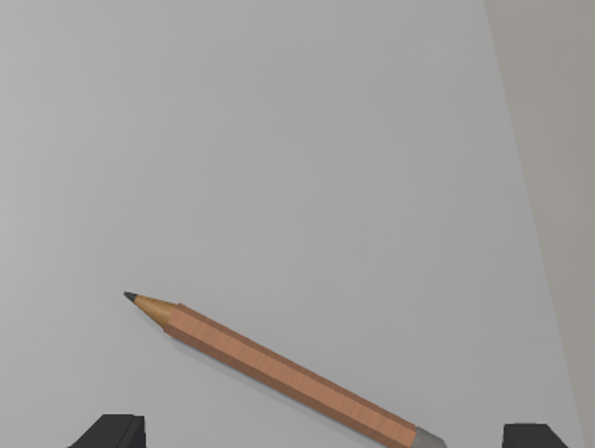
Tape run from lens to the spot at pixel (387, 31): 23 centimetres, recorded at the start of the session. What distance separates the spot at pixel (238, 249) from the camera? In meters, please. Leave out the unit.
0.203
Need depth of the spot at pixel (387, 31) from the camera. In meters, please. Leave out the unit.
0.23
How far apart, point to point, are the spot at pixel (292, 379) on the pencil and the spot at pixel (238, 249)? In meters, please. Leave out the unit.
0.041
